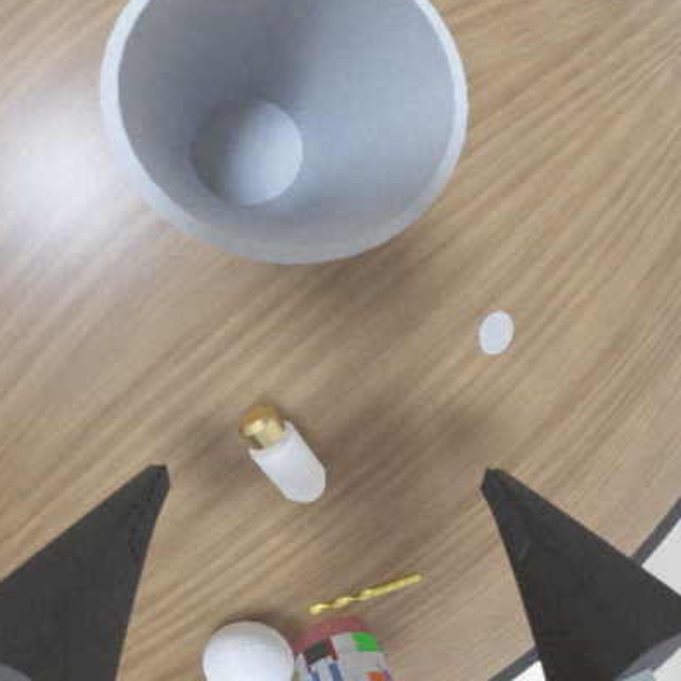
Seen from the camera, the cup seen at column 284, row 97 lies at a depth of 12.5 centimetres.
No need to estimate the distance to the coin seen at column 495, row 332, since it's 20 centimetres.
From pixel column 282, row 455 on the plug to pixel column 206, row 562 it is 9.4 centimetres.
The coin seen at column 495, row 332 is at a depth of 20 centimetres.
